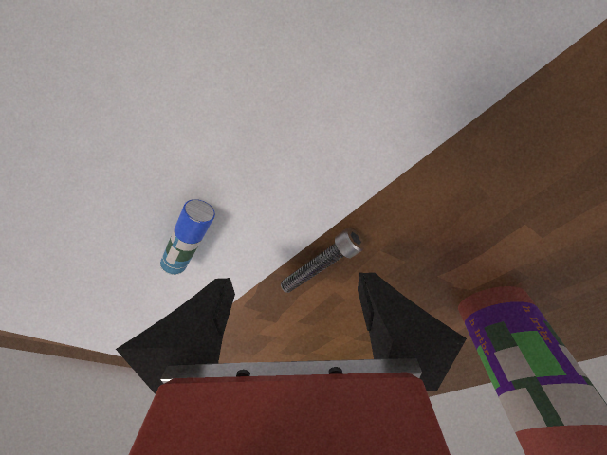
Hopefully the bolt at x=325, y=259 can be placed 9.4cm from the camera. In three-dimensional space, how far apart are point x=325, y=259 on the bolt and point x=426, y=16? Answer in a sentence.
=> The segment joining point x=325, y=259 on the bolt and point x=426, y=16 has a length of 13.5cm.
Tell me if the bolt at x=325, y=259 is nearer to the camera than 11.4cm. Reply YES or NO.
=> NO
